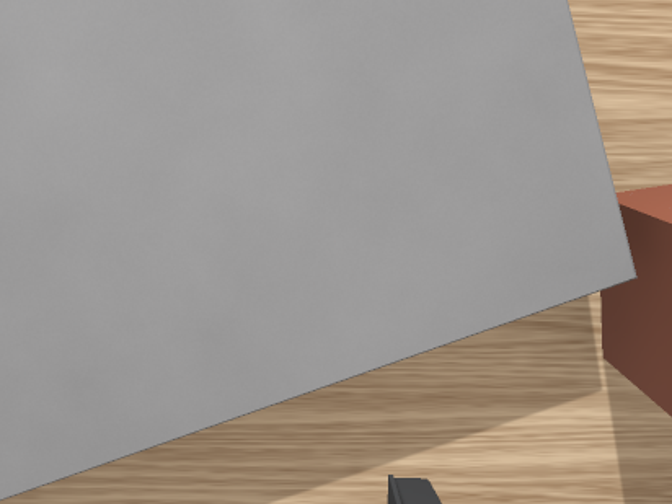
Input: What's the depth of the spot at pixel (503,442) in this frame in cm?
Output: 26.1 cm or so.
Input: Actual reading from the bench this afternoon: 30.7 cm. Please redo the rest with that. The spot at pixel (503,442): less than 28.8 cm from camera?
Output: no
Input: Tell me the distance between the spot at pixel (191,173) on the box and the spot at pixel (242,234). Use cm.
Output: I get 2.6 cm.
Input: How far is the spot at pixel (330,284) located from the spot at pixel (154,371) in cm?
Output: Straight line: 6.8 cm.
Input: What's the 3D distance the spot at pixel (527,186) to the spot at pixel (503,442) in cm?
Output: I get 12.9 cm.
